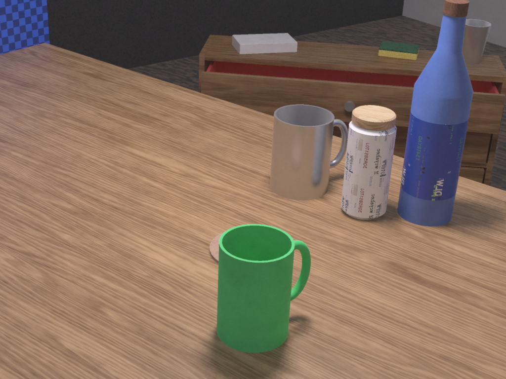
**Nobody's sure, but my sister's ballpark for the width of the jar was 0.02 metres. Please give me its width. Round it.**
roughly 0.06 metres

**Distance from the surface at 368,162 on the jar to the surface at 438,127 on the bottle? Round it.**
Estimated: 0.1 metres.

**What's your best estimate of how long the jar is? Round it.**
It's about 0.16 metres long.

